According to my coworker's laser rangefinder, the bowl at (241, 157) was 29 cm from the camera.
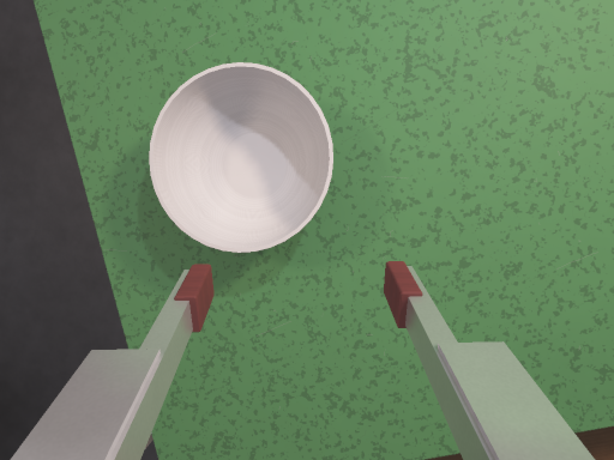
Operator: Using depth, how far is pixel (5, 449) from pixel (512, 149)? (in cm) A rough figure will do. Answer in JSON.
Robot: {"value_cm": 140}
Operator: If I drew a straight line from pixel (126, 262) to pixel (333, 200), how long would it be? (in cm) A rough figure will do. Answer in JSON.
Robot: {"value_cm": 17}
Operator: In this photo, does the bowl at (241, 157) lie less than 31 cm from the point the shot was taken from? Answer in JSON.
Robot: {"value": true}
